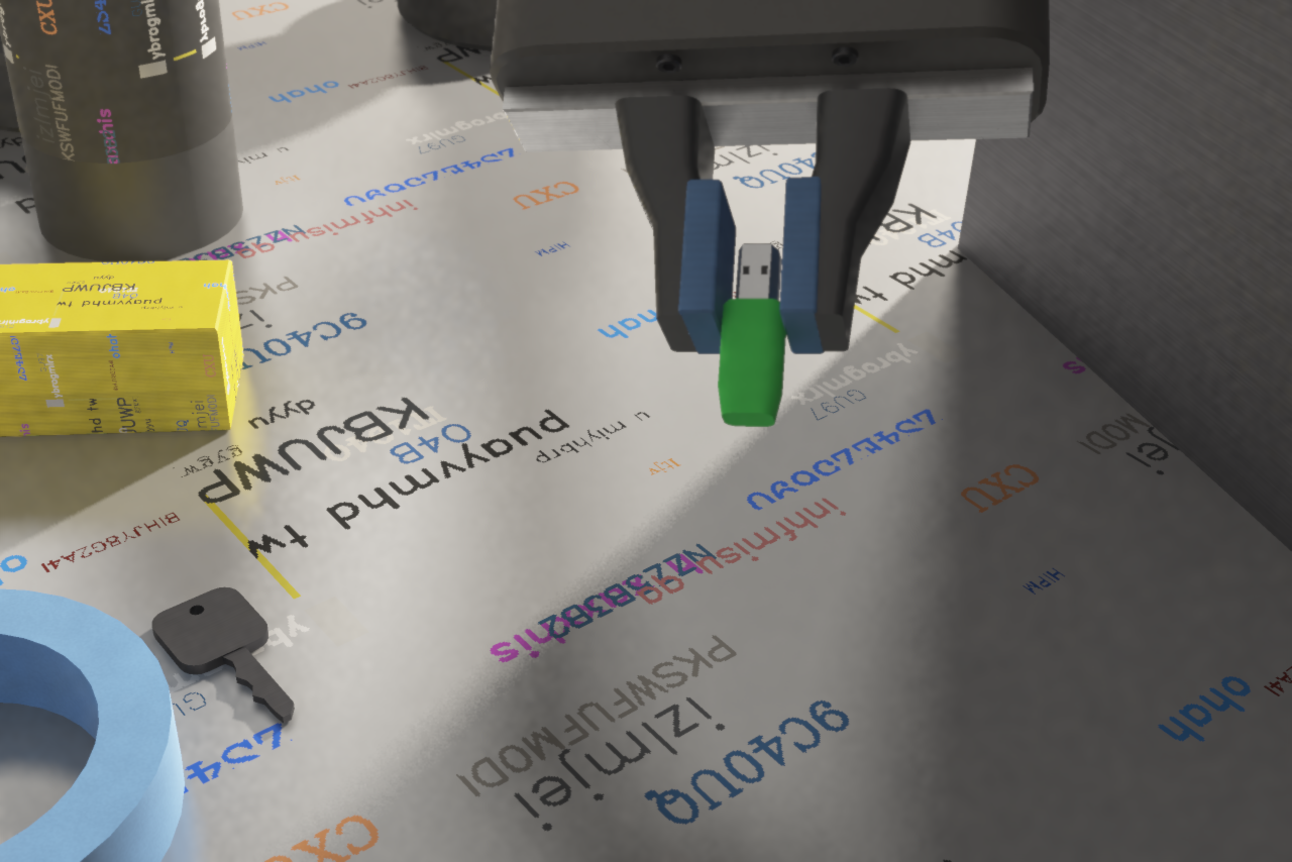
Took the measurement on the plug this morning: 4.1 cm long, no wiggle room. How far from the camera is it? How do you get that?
Real size = 4.1 cm (given)
Opposite edges: (748, 426), (758, 243)
Size in pixels = √((758 − 748)² + (426 − 243)²) = 183 px
Focal length ≈ 1630 px
Distance from the camera = focal length × real size / size in pixels = 1630 × 4.1 / 183 = 36.5 cm
